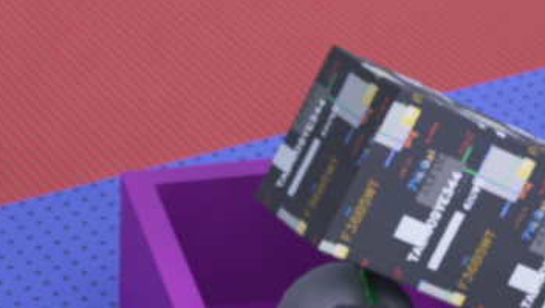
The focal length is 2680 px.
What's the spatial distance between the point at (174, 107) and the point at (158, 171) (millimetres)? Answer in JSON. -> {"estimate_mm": 1887}
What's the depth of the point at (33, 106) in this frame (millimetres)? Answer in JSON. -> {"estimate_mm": 3119}
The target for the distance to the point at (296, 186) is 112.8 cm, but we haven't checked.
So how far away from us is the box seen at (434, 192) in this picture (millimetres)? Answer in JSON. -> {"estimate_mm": 1133}
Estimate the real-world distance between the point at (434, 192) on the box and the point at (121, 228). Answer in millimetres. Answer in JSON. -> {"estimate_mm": 184}
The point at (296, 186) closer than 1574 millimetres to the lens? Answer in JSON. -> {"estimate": true}
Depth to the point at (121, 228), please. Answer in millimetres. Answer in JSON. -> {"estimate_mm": 1253}
